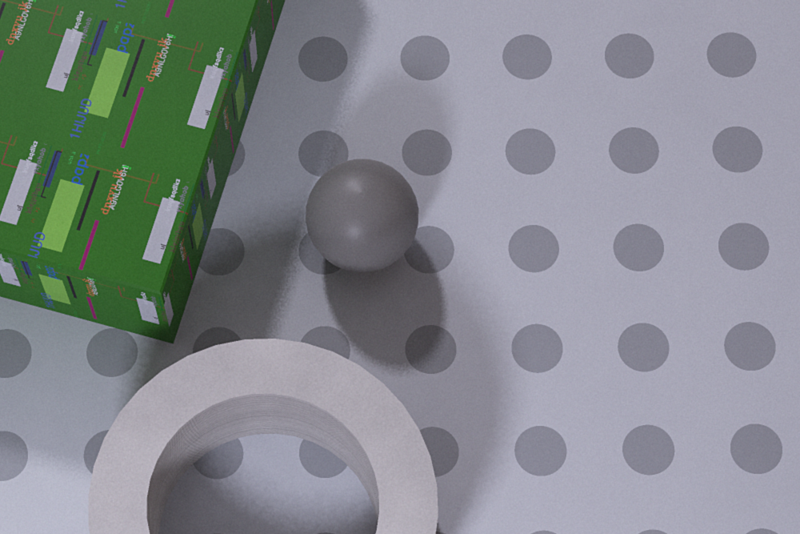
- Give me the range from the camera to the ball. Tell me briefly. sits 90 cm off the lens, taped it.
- The range from the camera to the ball is 90 cm.
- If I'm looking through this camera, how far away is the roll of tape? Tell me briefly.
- The roll of tape sits 88.1 cm from the camera.
